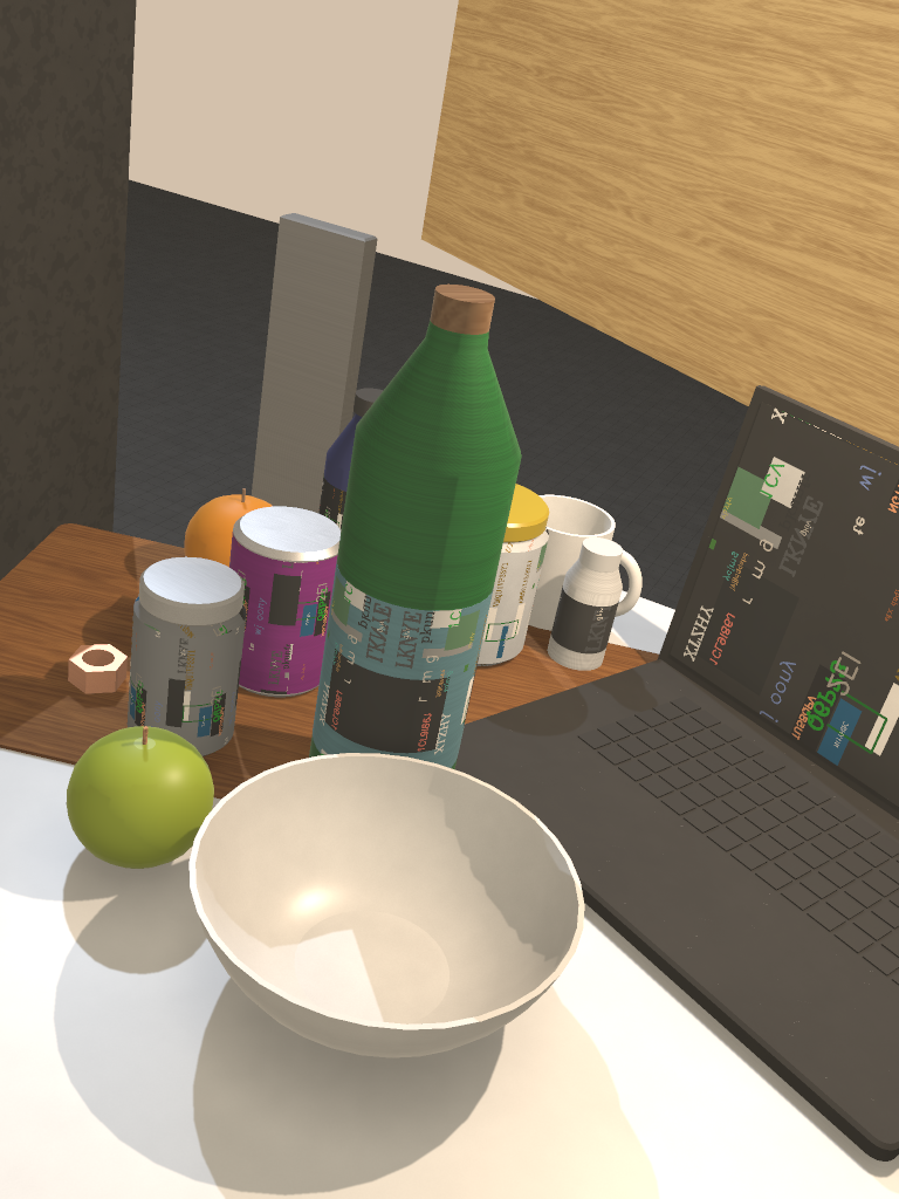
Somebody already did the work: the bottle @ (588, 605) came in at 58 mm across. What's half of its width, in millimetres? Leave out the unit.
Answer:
29
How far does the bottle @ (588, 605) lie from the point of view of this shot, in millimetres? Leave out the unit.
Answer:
1213
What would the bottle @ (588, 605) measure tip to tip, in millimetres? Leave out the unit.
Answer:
136
